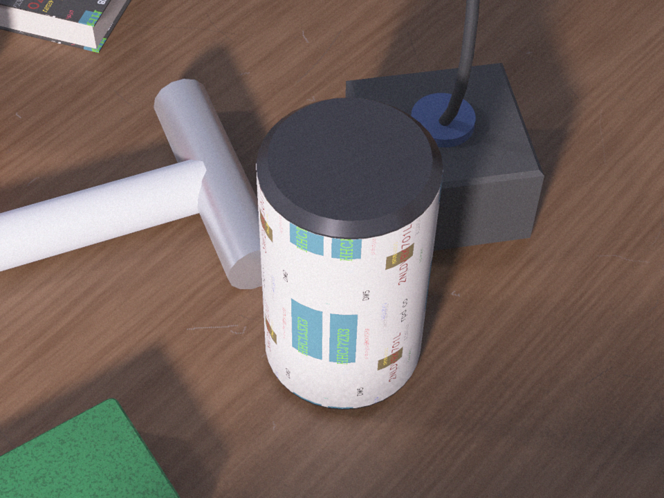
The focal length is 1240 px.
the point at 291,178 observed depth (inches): 16.9
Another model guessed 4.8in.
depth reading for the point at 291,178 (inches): 16.9
